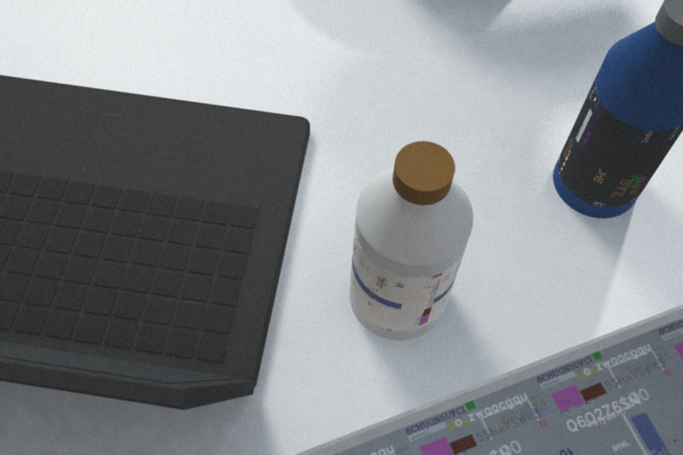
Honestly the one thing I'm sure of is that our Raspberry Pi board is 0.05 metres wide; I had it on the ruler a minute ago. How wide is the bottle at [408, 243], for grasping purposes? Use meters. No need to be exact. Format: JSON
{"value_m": 0.06}
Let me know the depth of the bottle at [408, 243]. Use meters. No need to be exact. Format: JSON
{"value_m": 0.41}
